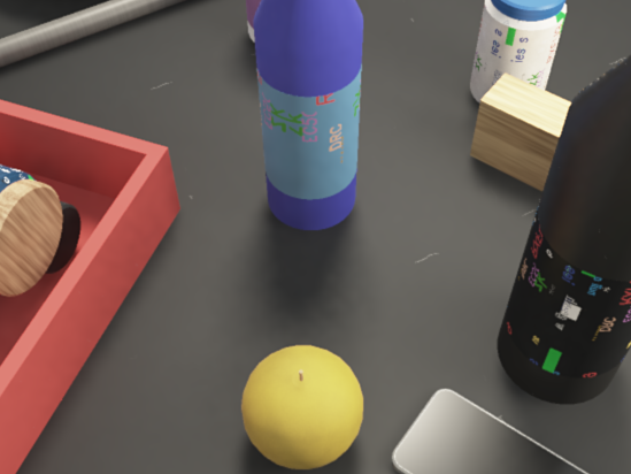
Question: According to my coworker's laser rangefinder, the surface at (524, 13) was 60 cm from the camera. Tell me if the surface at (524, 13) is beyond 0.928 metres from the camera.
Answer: no

